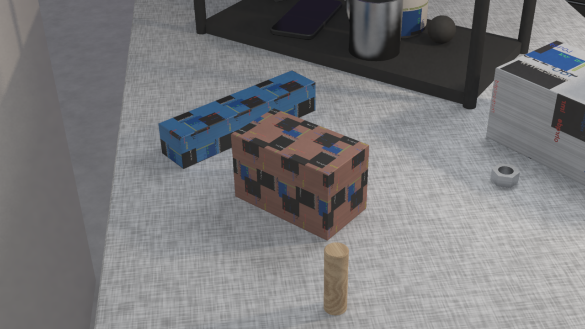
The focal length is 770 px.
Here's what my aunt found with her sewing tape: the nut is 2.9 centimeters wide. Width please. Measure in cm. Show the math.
True size ≈ 2.9 cm (given)
No estimate is needed, so the answer is 2.9 cm.
